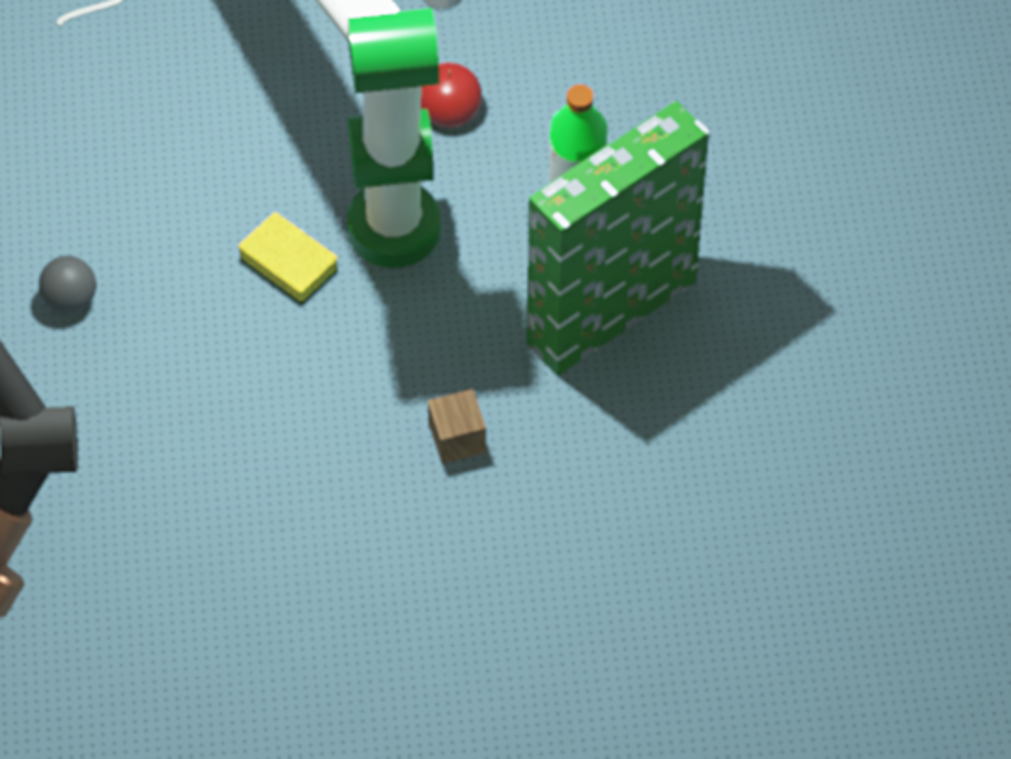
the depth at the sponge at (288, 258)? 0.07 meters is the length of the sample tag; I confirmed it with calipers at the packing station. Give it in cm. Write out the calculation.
True size ≈ 10.3 cm
Edge pixels: (253, 232), (322, 283)
Size in pixels = √((322 - 253)² + (283 - 232)²) = 86 px
Focal length ≈ 3560 px
Distance from the camera = focal length × true size / size in pixels = 3560 × 10.3 / 86 = 426.4 cm
